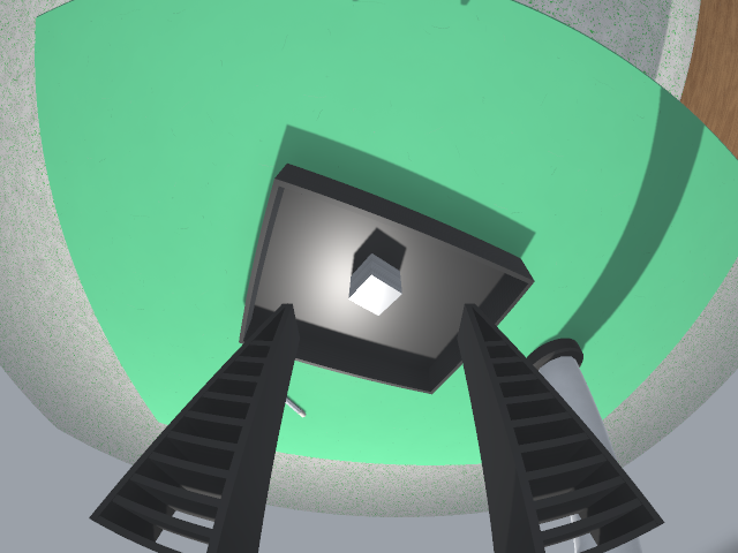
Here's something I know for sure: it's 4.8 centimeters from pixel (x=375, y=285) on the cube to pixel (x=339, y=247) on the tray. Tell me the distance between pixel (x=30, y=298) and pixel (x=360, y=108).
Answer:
240.7 centimeters
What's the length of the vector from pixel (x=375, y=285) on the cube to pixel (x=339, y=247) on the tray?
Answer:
It's 4.8 centimeters.
